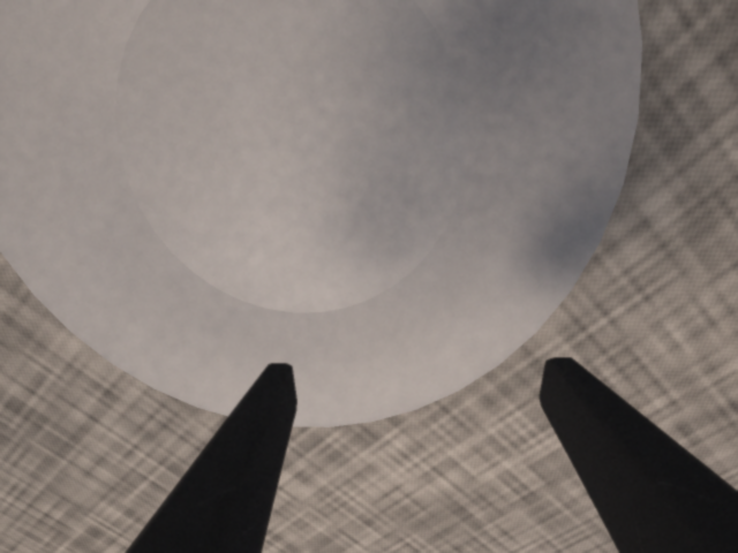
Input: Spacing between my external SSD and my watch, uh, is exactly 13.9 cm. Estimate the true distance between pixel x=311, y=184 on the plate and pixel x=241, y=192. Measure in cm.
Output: 3 centimetres
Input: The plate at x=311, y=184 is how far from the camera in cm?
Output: 15 centimetres
